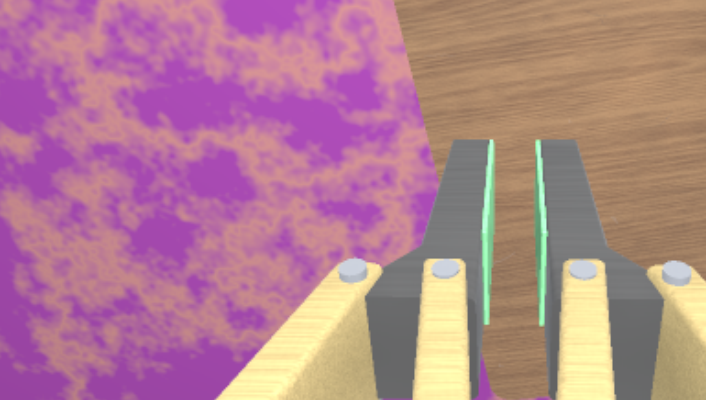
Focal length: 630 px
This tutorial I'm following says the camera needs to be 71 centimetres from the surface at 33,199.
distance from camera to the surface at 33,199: 39.1 centimetres
